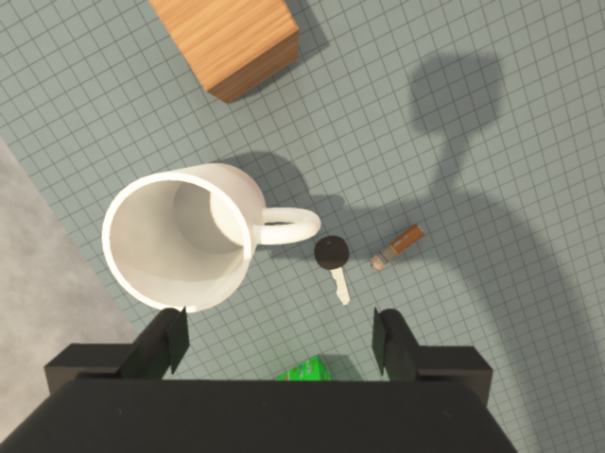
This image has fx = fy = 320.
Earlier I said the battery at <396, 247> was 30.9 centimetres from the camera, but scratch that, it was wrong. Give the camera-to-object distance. around 23.4 centimetres
